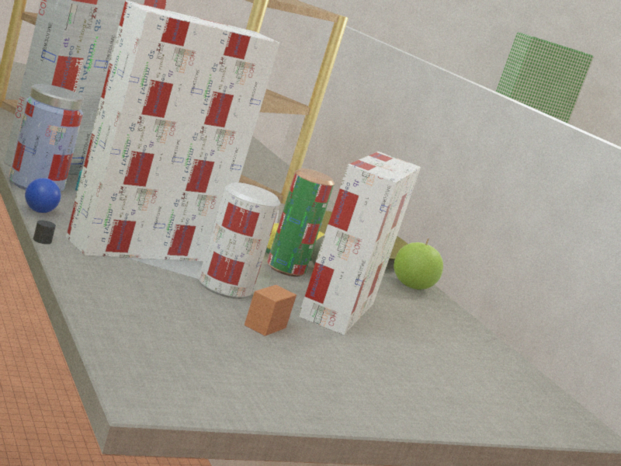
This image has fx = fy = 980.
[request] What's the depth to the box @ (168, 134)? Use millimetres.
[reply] ~1120 mm
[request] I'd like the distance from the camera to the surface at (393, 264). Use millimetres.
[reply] ~1475 mm
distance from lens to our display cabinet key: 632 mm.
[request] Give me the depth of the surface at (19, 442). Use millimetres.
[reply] ~2330 mm
